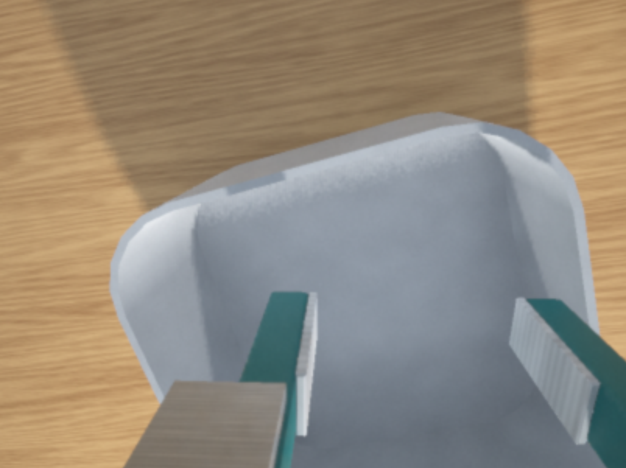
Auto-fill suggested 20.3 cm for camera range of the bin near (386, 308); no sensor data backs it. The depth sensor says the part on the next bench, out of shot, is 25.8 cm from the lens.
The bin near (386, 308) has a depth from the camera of 21.2 cm.
